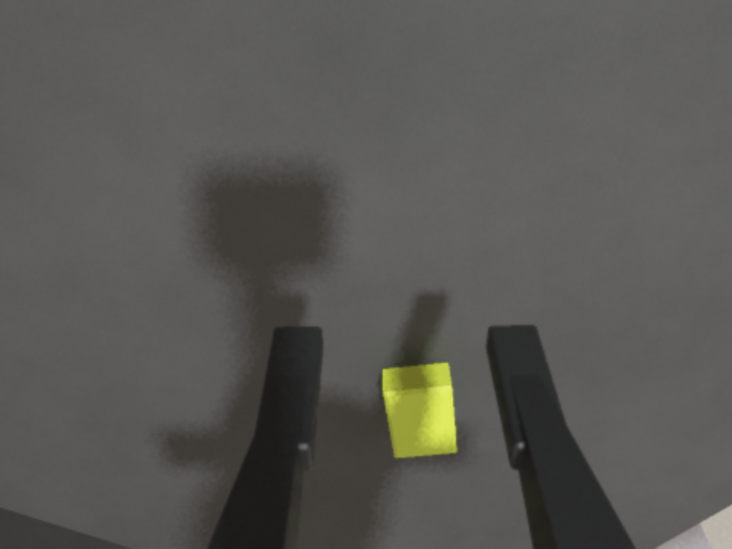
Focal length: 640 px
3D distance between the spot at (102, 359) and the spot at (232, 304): 5.4 cm
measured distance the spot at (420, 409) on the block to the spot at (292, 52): 12.3 cm
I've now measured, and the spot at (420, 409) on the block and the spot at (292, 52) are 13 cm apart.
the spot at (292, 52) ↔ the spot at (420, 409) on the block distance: 13 cm
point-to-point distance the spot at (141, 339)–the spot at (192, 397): 3.3 cm
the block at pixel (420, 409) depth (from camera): 22.9 cm
